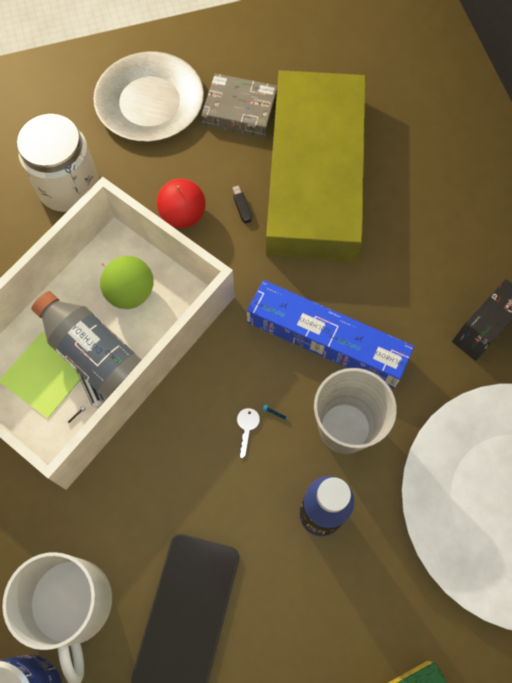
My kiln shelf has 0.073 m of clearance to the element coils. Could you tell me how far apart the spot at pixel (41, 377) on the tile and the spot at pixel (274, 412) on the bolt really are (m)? 0.277 m.
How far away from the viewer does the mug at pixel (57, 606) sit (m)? 0.756 m.
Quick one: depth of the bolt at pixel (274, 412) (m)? 0.828 m.
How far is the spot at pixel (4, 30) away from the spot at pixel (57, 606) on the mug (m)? 1.886 m.
